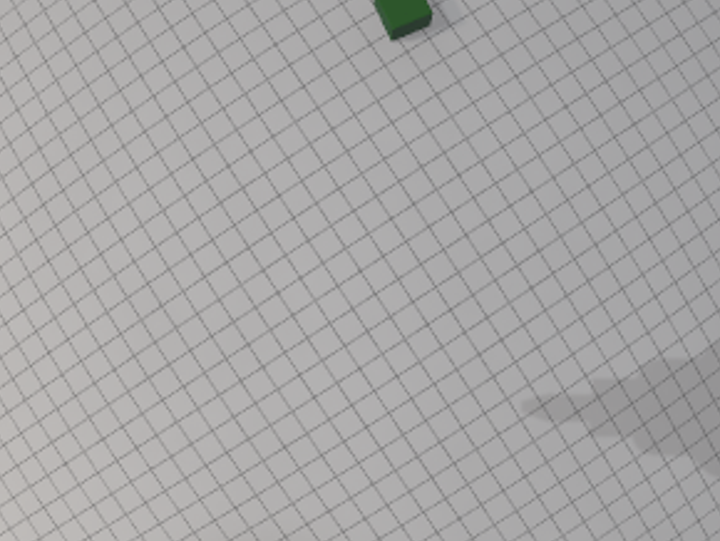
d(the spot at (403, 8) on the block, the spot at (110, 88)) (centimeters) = 14
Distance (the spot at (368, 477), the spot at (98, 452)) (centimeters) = 12.8
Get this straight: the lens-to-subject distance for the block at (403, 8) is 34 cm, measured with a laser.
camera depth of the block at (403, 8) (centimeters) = 34
